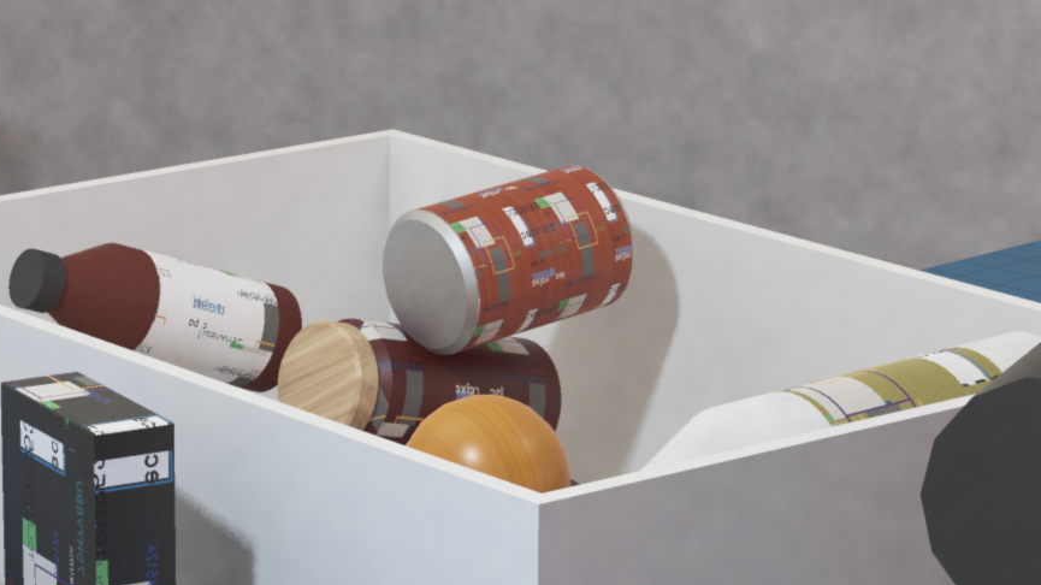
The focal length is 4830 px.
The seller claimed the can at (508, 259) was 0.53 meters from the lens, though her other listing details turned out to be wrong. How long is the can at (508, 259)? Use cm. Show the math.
Distance from the camera ~ 241.6 cm
Endpoints: (388, 294), (629, 225)
Apparent size = sqrt((629 - 388)**2 + (294 - 225)**2) = 251 px
Physical size = distance from the camera * apparent size / focal length = 241.6 * 251 / 4830 = 12.6 cm
